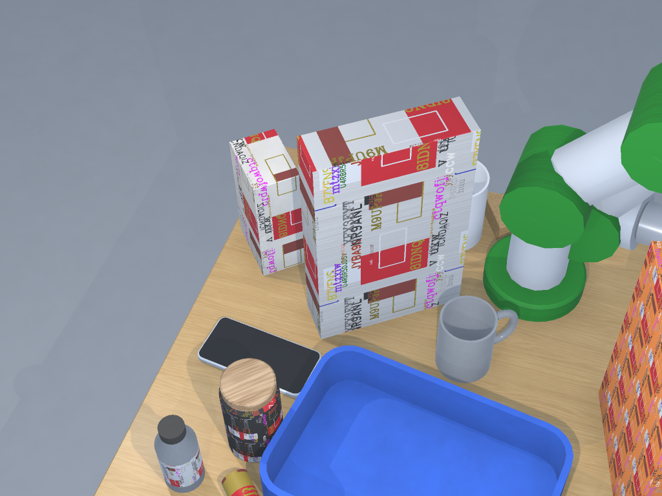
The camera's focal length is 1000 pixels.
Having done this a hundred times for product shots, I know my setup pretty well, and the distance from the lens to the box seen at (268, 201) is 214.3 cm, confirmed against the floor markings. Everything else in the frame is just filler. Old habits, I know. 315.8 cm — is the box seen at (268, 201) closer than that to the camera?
yep
